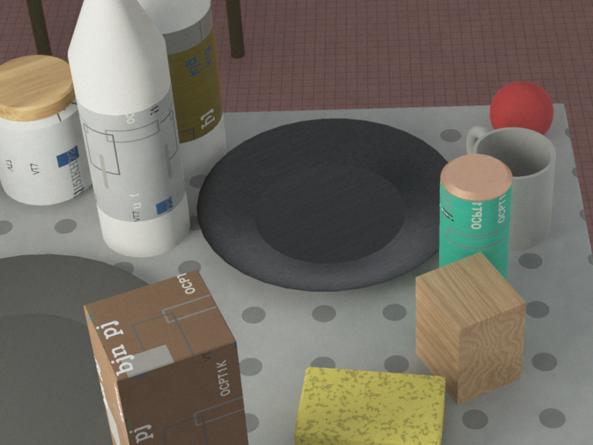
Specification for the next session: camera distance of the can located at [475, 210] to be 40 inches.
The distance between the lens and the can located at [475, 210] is 41 inches.
